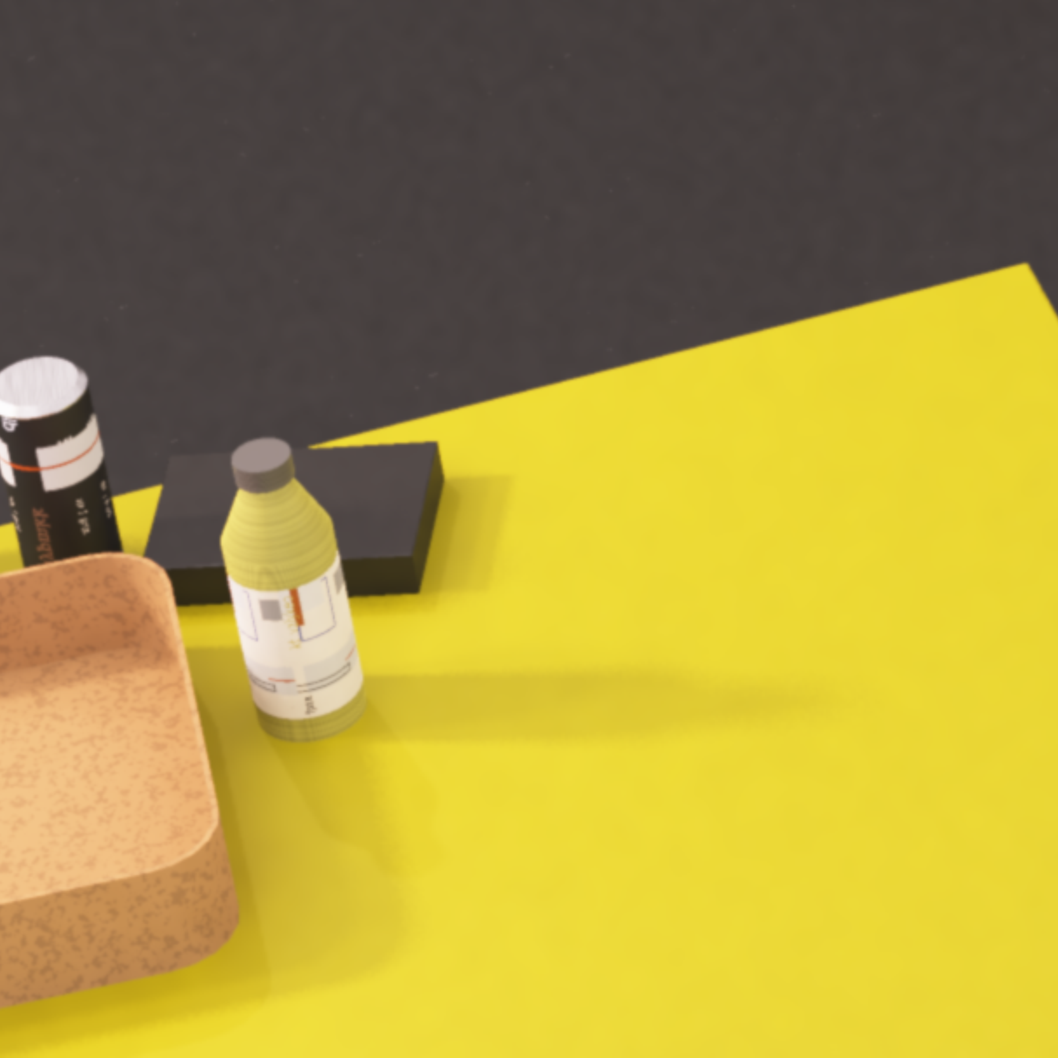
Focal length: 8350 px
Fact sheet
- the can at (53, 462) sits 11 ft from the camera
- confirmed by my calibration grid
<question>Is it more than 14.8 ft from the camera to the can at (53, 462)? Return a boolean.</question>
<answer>False</answer>
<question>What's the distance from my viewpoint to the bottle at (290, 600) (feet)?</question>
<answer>10.7</answer>
